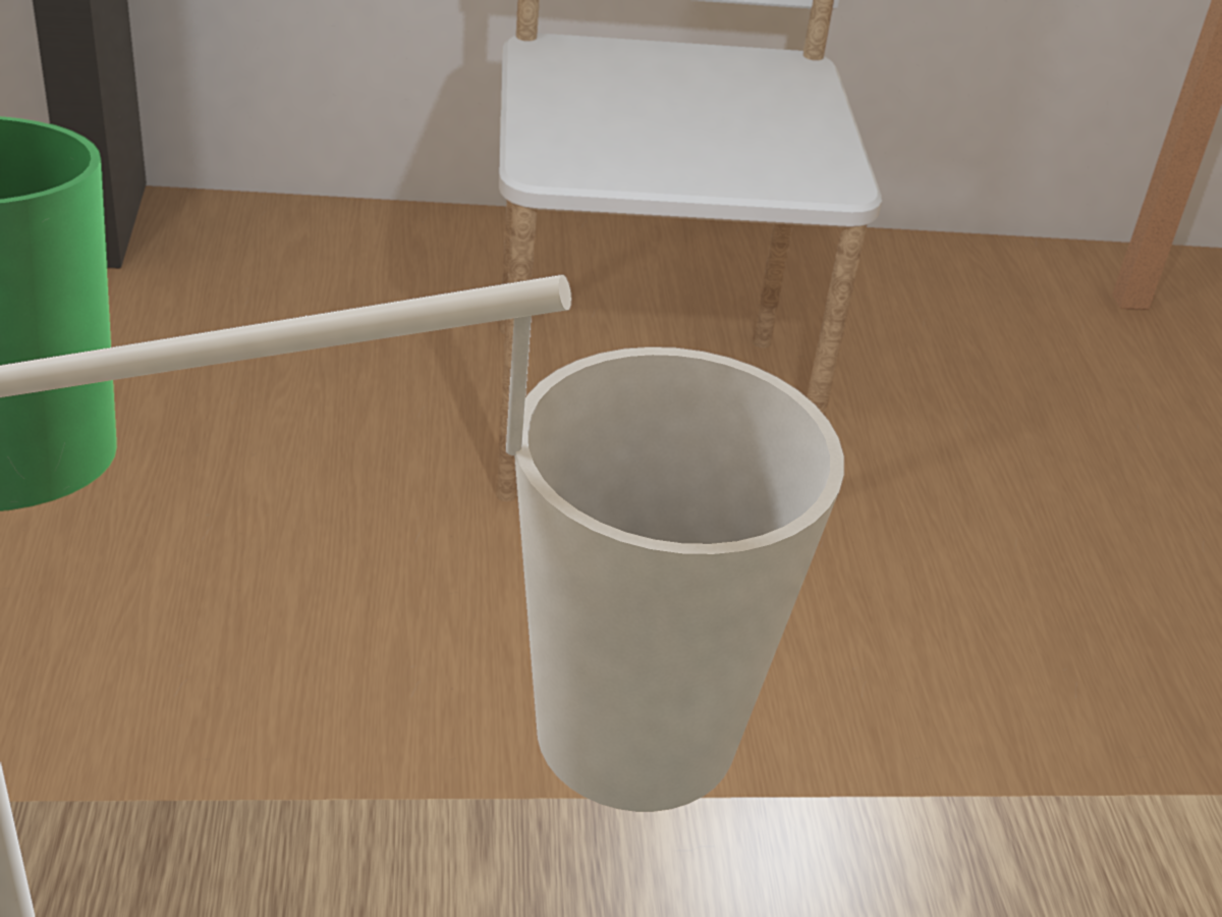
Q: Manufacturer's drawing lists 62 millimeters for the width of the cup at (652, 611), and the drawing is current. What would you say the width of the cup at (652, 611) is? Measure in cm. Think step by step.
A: Actual size = 6.2 cm (given)
Answer: 6.2 cm
